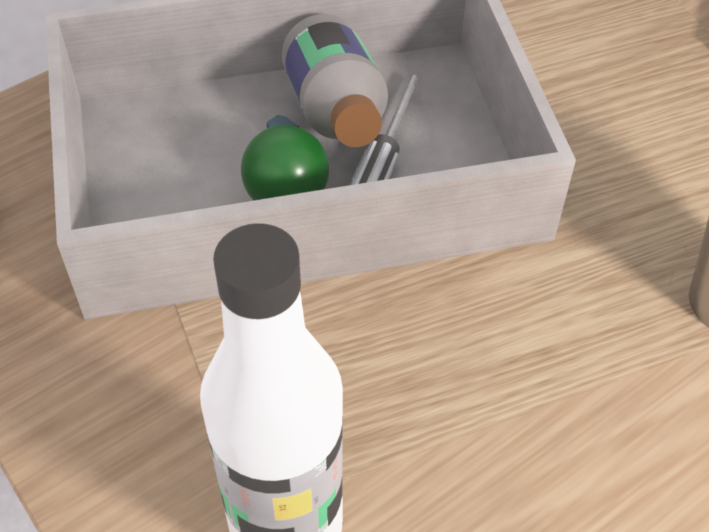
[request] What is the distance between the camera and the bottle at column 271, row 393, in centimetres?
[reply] 38.9 cm
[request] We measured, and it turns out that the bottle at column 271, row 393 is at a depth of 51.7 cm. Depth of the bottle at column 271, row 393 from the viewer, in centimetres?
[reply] 51.7 cm
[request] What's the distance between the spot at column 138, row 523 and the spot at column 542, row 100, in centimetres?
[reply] 45.5 cm
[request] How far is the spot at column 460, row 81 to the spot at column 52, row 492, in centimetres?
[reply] 53.4 cm
